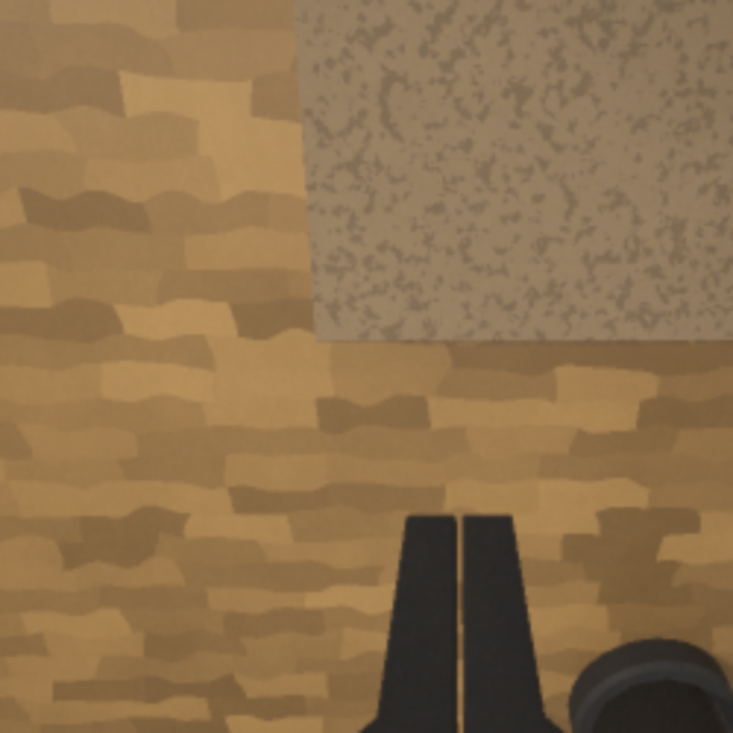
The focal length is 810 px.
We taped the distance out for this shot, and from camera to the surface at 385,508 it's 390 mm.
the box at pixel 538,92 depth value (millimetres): 272
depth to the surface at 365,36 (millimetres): 270
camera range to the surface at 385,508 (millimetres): 390
